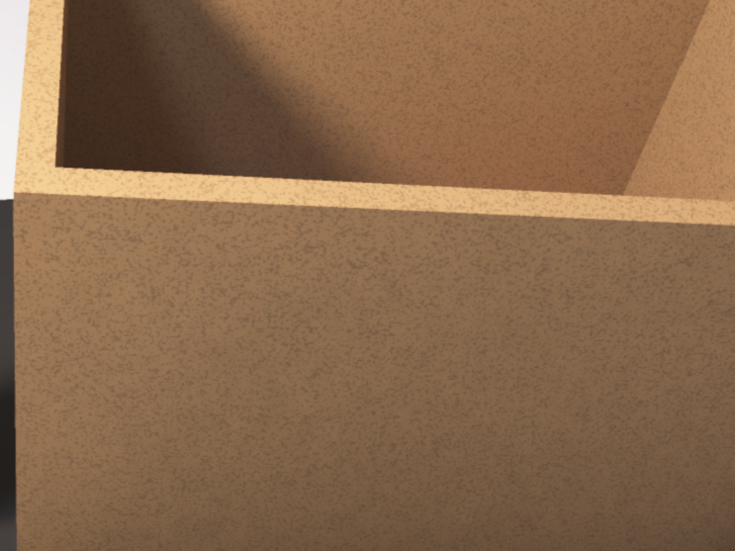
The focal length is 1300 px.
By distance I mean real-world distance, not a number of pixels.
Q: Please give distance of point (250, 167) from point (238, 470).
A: 19.1 cm
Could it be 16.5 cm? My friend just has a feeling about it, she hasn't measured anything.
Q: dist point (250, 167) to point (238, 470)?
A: 19.1 cm
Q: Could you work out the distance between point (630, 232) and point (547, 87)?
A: 21.4 cm
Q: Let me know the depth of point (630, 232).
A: 40.2 cm
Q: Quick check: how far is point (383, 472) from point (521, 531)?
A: 7.6 cm
